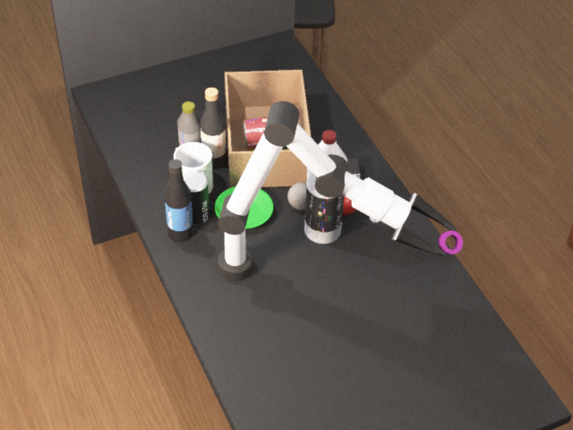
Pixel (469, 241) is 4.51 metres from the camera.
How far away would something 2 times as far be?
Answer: 9.02 metres
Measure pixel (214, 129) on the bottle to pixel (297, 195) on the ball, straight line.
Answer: Approximately 0.35 metres
